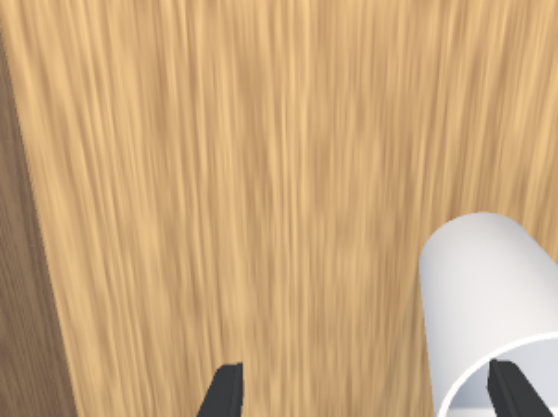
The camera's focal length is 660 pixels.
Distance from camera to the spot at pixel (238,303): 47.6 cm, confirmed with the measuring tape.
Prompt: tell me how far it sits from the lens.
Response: 47.6 cm

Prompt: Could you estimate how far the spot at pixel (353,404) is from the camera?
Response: Approx. 52.9 cm

